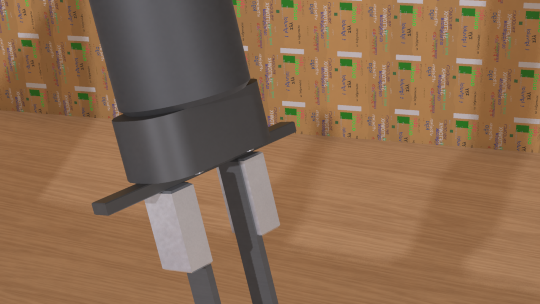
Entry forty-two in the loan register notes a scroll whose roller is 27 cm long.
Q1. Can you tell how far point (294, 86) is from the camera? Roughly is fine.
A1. 284 cm

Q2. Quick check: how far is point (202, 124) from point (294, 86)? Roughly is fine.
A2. 239 cm

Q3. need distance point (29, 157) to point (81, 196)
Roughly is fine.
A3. 31 cm

